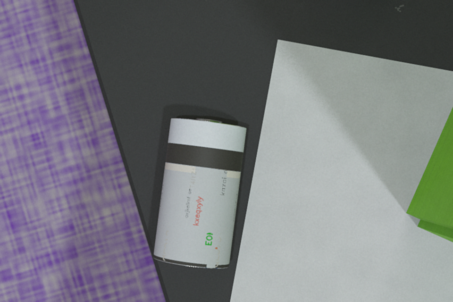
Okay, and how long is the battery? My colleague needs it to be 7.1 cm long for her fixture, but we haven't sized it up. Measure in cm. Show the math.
Distance ≈ 39.0 cm
Endpoints: (190, 266), (209, 119)
Size in pixels = √((209 − 190)² + (266 − 119)²) = 148 px
Focal length ≈ 940 px
Real size = distance × size in pixels / focal length = 39.0 × 148 / 940 = 6.1 cm
